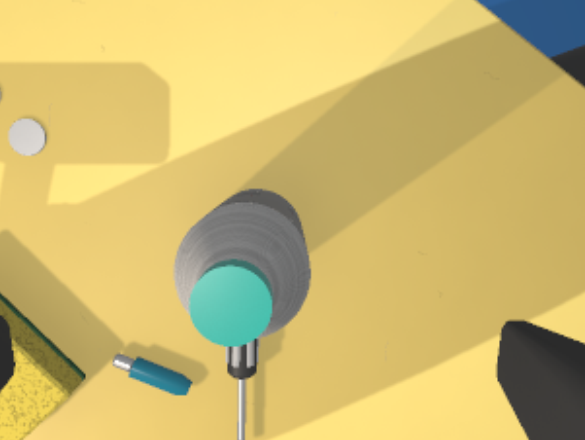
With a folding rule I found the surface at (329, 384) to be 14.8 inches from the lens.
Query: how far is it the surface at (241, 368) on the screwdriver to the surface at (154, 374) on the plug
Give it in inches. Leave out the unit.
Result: 2.3
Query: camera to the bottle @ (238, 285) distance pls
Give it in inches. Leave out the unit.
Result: 7.5
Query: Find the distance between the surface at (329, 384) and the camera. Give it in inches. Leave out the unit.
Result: 14.8
